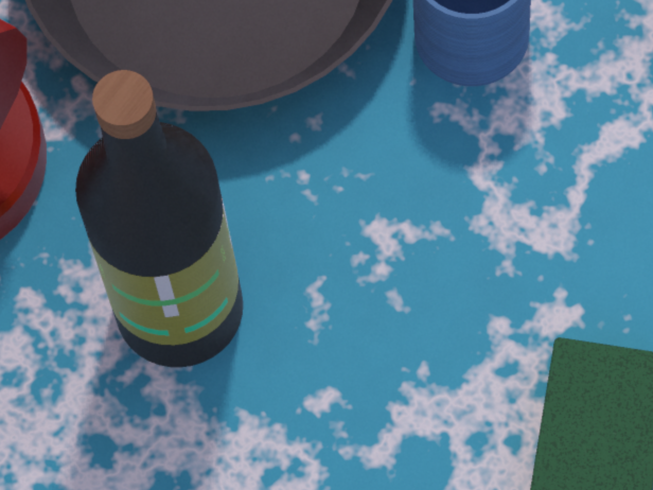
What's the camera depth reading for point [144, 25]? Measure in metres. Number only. 1.81
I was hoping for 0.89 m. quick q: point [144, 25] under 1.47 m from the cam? Nope.
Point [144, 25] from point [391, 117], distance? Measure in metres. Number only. 0.16
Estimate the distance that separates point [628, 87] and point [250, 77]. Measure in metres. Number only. 0.23
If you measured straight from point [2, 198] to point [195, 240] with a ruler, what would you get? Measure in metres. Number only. 0.21
